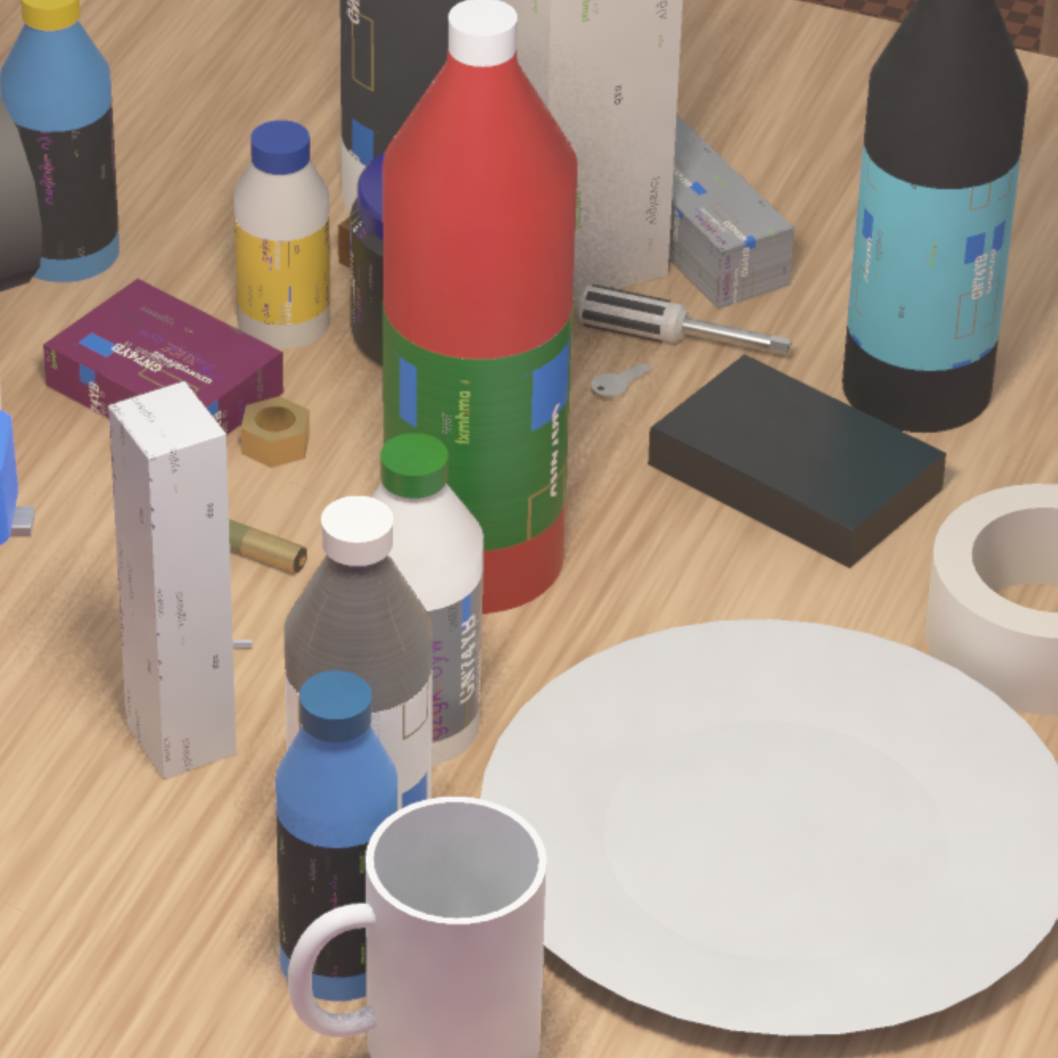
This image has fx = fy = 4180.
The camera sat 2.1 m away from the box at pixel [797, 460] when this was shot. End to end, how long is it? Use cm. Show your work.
Distance ≈ 210.0 cm (your figure)
Endpoints: (682, 402), (910, 516)
Span in pixels = √((910 - 682)² + (516 - 402)²) = 255 px
Real span = distance · span in pixels / focal length = 210.0 · 255 / 4180 = 12.8 cm
